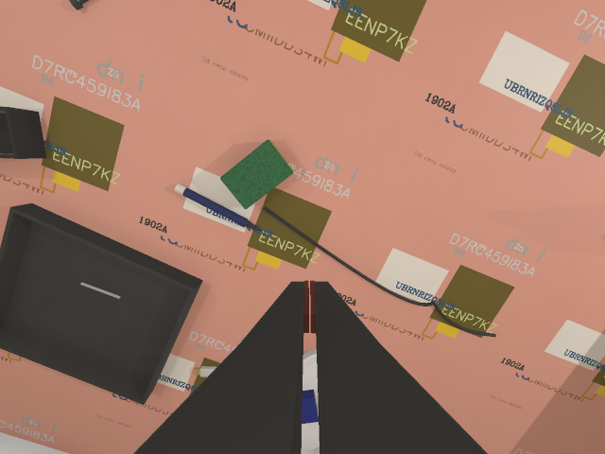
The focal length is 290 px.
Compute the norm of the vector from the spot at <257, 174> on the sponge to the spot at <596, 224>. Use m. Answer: 0.522
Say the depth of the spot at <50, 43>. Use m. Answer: 0.392
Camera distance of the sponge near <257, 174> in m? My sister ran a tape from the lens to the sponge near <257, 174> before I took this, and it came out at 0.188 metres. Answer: 0.188
